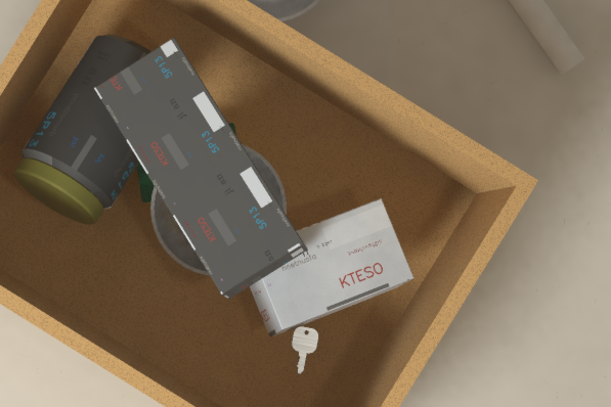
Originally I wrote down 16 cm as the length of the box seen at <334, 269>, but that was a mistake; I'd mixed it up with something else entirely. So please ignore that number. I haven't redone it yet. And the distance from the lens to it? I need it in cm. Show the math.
Real size ~ 12.6 cm
Endpoints: (254, 295), (397, 239)
Size in the image = sqrt((397 - 254)**2 + (295 - 239)**2) = 154 px
Focal length ~ 2110 px
Depth = focal length * real size / size in the image = 2110 * 12.6 / 154 = 172.6 cm
